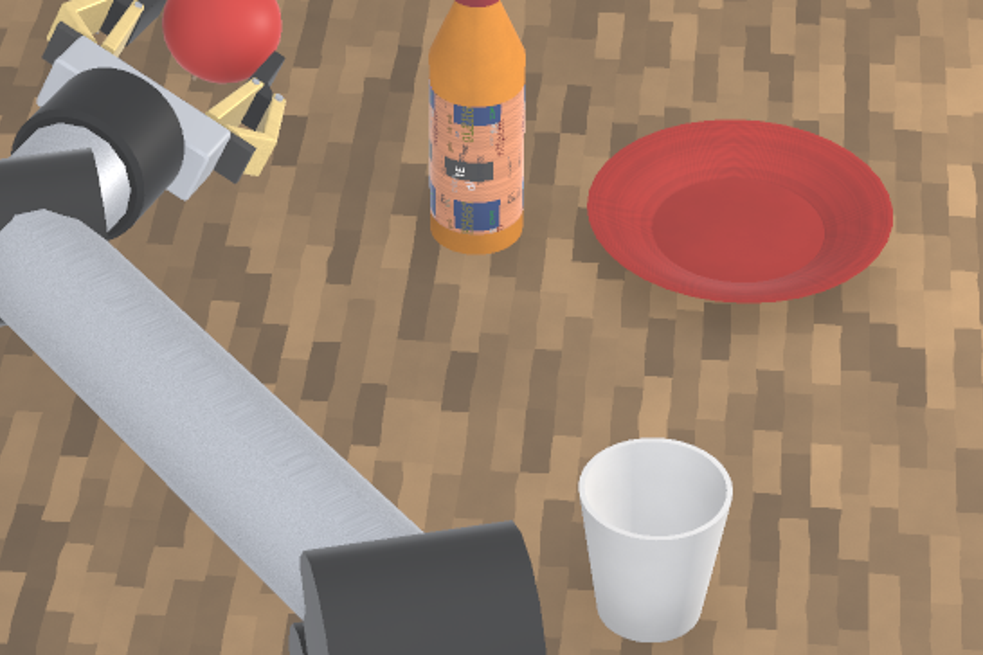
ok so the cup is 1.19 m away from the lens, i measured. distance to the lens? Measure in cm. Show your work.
Distance from the camera = 119.0 cm (from the question)
Answer: 119.0 cm
